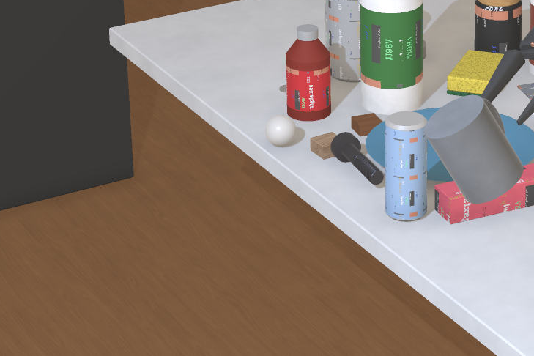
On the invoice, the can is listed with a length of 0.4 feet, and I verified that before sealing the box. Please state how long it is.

0.4 feet

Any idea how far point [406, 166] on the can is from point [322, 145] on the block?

0.6 feet

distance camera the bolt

7.7 feet

